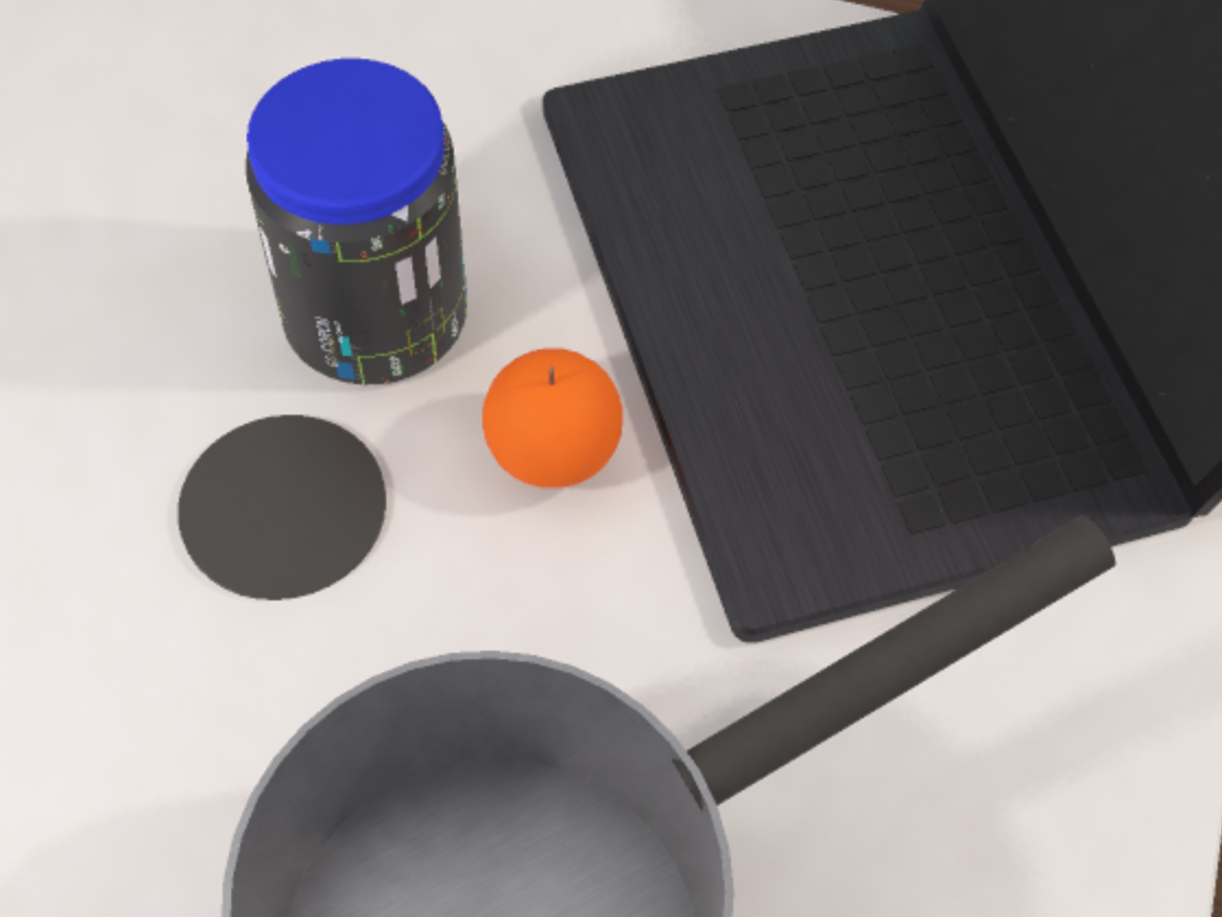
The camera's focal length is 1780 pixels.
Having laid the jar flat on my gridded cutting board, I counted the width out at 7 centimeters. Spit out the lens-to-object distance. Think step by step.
True size = 7.0 cm, as given
Opposite edges: (260, 233), (457, 209)
Size in pixels = √((457 − 260)² + (233 − 209)²) = 198 px
Distance = focal length × true size / size in pixels = 1780 × 7.0 / 198 = 62.9 cm
